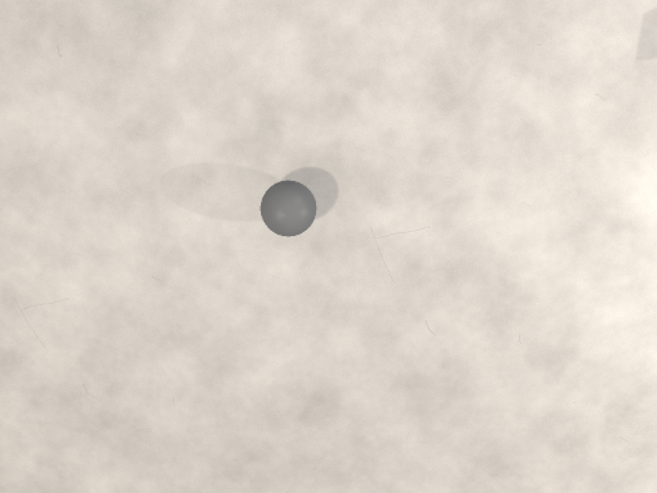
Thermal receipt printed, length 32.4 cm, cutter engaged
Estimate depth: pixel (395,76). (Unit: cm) 41.4
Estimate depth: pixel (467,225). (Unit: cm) 45.3
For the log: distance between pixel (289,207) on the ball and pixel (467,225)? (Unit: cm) 14.9
